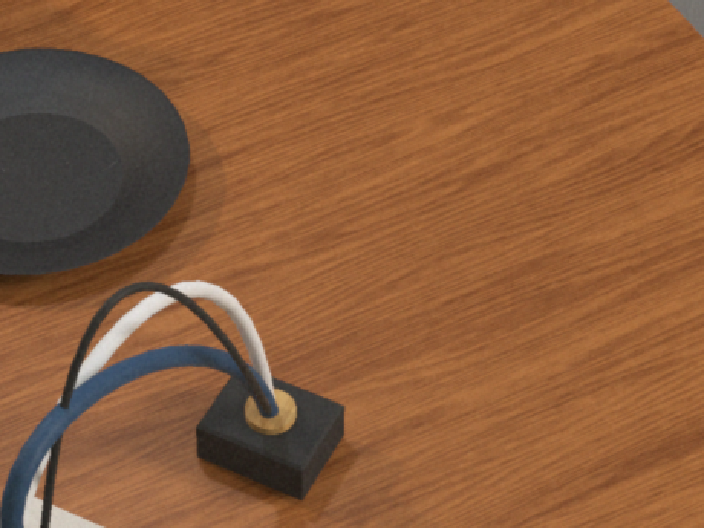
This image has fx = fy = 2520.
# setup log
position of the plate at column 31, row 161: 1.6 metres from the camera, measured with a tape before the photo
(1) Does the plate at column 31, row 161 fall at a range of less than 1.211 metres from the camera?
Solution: No
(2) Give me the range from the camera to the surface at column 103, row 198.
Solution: The depth is 1.58 metres.
